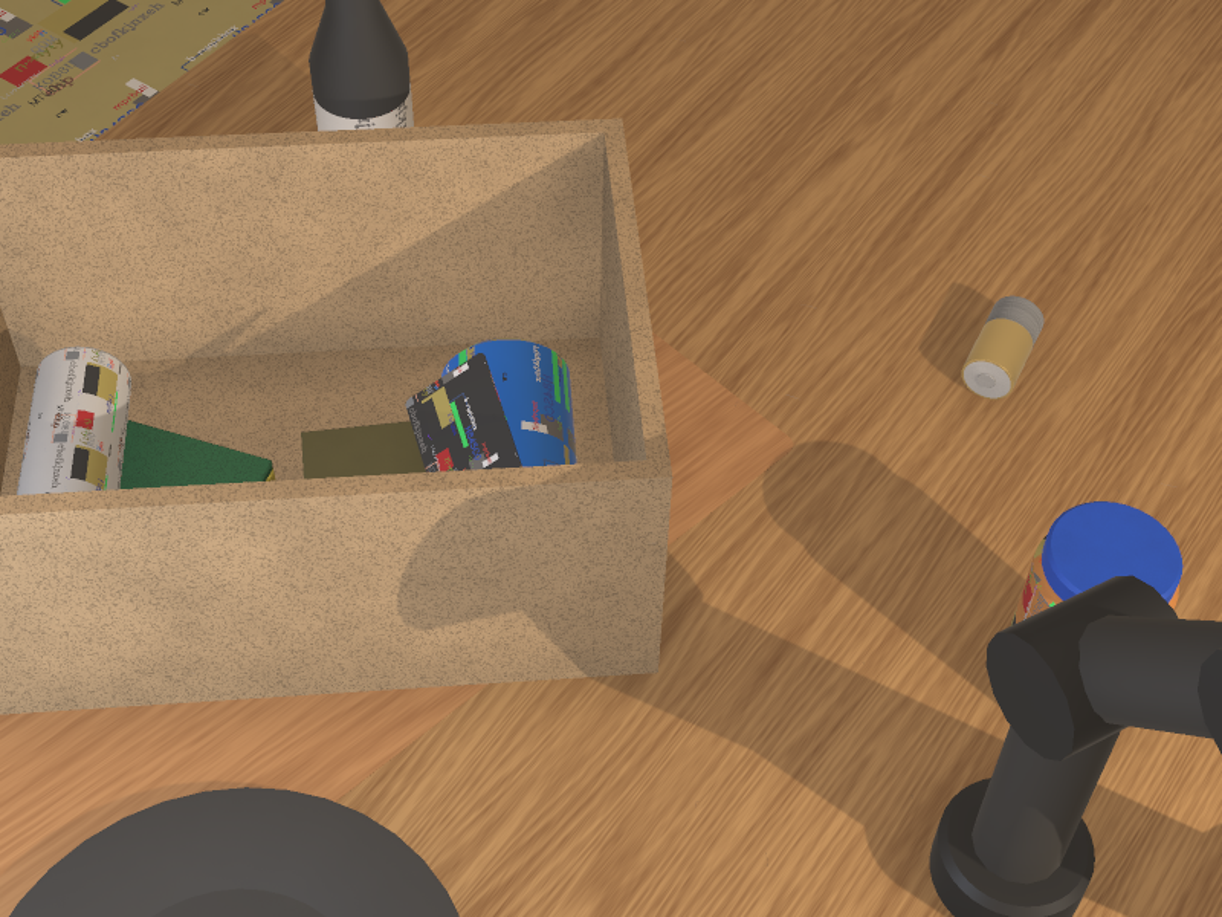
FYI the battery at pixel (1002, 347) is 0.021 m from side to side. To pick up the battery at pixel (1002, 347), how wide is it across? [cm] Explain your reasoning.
True size = 2.1 cm (given)
So the width is 2.1 cm.
